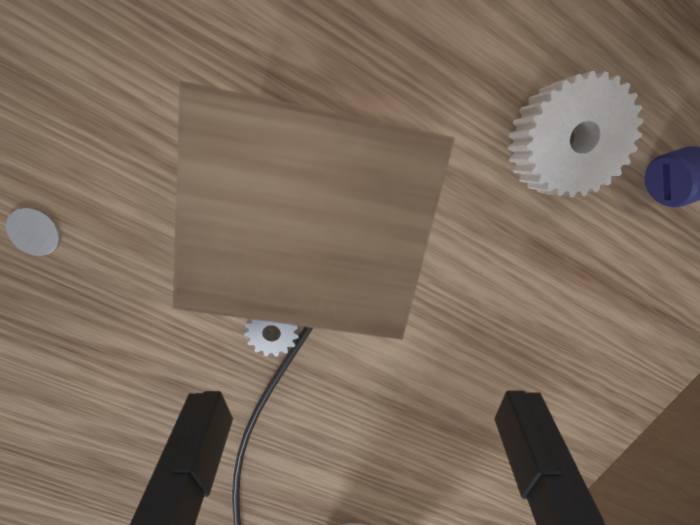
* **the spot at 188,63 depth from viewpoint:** 0.124 meters.
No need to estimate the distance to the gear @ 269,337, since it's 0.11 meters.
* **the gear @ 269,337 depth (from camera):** 0.11 meters.
